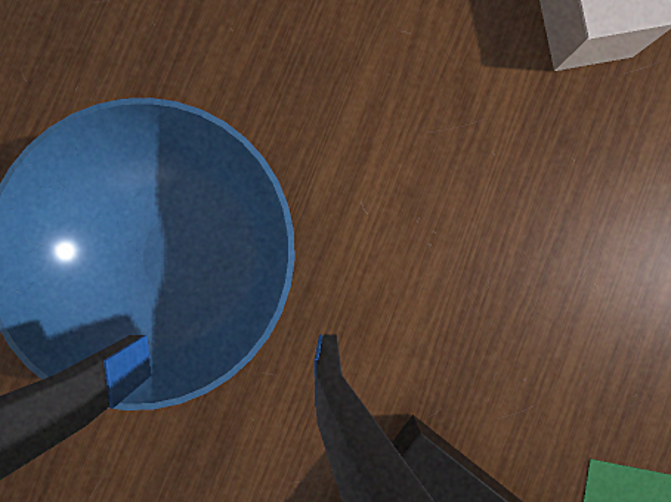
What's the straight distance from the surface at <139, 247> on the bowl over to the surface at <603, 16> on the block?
0.308 m
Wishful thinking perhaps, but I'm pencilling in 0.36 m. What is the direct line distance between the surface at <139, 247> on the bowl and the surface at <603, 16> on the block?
0.308 m
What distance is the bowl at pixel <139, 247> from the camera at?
0.197 m
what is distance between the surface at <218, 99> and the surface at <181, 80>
0.028 m
